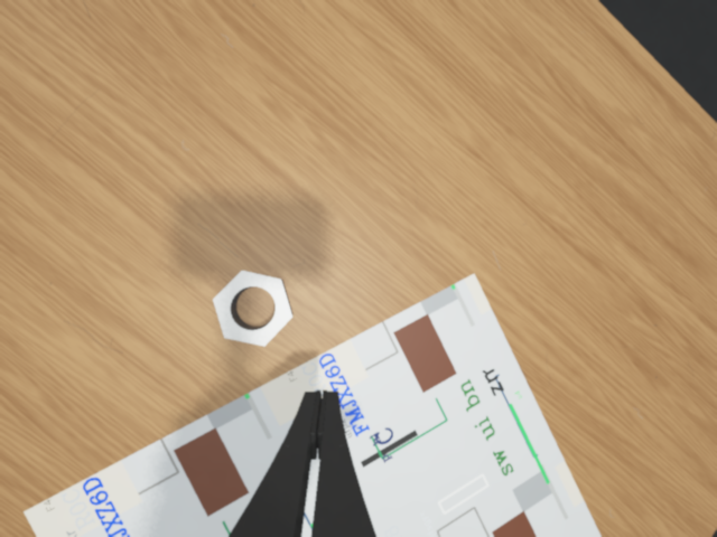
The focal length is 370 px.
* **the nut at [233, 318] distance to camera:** 20.6 centimetres.
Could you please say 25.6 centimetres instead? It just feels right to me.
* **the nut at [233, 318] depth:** 20.6 centimetres.
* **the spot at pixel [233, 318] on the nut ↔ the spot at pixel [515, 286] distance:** 18.5 centimetres.
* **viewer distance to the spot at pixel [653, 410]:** 26.4 centimetres.
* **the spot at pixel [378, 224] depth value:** 23.9 centimetres.
